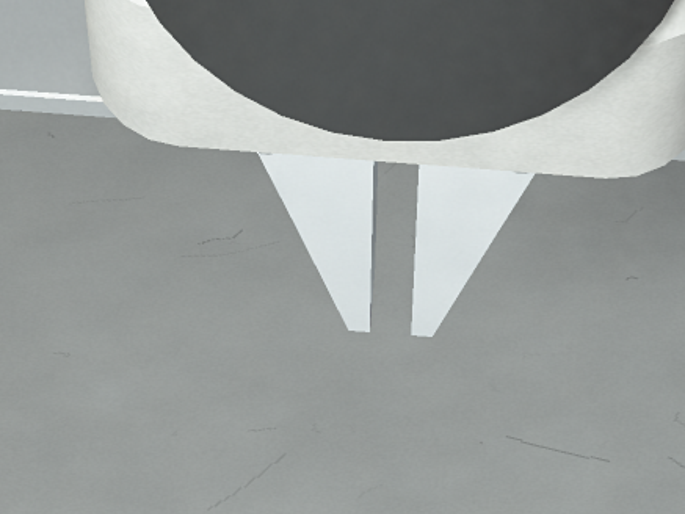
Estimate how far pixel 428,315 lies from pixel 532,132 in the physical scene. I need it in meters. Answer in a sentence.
Measured point to point, pixel 532,132 and pixel 428,315 are 0.102 m apart.
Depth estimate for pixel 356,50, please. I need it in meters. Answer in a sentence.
Seen from the camera, pixel 356,50 lies at a depth of 0.544 m.
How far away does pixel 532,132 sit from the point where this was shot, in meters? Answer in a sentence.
Pixel 532,132 is at a depth of 0.607 m.
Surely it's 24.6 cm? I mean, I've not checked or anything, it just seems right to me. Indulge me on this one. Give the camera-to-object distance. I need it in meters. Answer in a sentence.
Pixel 532,132 is at a depth of 0.607 m.
